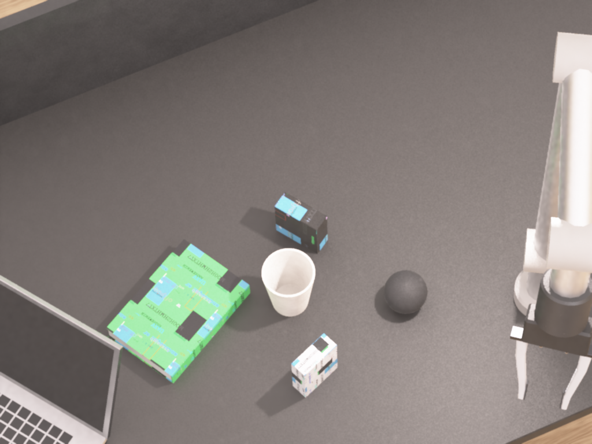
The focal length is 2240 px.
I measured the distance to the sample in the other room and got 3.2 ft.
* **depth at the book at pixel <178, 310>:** 11.2 ft.
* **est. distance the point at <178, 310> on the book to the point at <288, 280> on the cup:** 0.6 ft.
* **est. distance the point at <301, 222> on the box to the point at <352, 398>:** 0.9 ft.
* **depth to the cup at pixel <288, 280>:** 11.3 ft.
